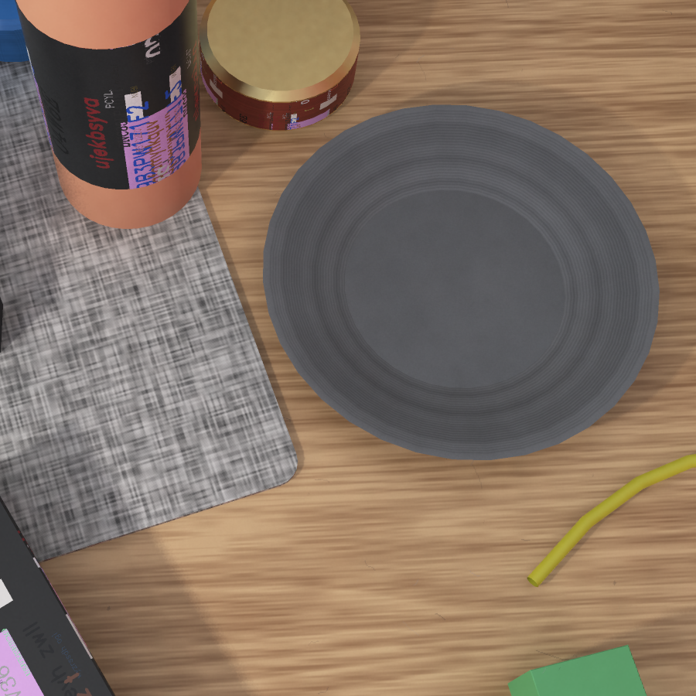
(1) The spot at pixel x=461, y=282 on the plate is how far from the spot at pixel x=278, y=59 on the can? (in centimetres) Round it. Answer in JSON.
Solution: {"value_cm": 15}
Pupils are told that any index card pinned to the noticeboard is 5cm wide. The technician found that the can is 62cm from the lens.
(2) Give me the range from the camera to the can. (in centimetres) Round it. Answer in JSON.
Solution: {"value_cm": 62}
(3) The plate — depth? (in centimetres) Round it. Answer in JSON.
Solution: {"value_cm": 61}
